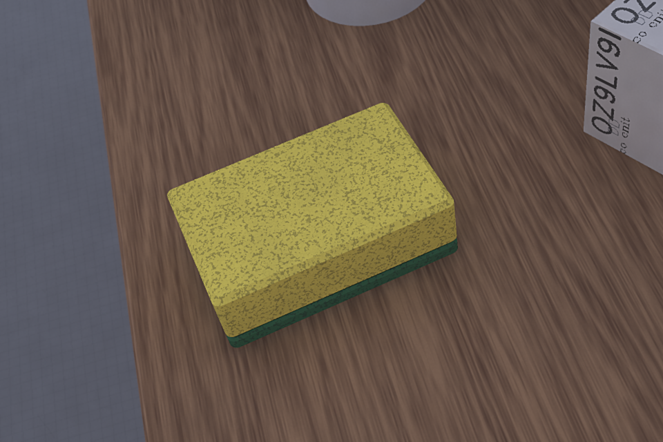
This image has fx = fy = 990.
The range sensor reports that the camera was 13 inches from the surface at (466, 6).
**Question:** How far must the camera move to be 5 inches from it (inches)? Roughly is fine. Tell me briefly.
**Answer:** Going by the figure you gave, it's 8 inches.

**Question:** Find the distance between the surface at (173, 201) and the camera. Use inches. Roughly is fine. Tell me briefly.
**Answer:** The distance between the lens and the surface at (173, 201) is 10 inches.

